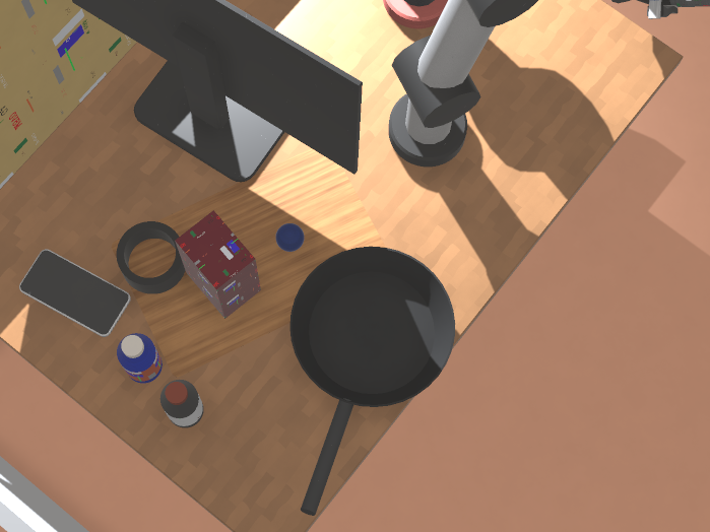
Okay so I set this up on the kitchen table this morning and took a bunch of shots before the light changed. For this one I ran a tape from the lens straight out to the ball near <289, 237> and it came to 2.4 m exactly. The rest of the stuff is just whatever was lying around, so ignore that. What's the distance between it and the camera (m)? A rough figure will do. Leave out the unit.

2.4

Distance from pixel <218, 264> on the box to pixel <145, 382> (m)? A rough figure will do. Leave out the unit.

0.3

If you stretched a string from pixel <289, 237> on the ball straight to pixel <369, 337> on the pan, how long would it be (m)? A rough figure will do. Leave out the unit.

0.2

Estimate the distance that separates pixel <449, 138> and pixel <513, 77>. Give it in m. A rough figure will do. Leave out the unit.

0.2

